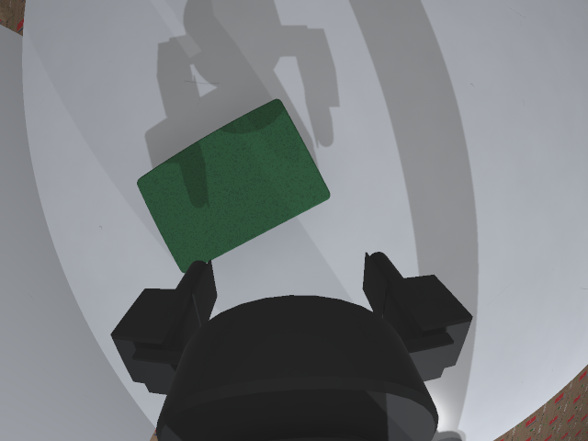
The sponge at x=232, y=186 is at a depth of 175 mm.
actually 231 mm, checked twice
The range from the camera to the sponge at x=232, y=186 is 231 mm.
